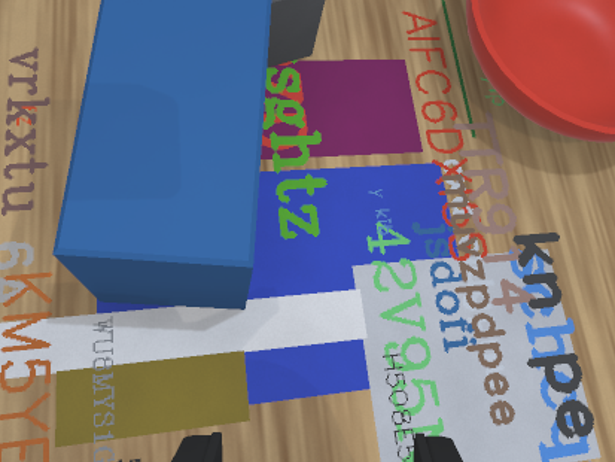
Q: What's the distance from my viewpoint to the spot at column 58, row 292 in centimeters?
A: 21.5 centimetres
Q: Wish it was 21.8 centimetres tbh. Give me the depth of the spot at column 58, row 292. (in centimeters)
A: 21.5 centimetres
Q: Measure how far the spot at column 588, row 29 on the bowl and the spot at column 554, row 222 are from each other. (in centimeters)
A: 10.9 centimetres
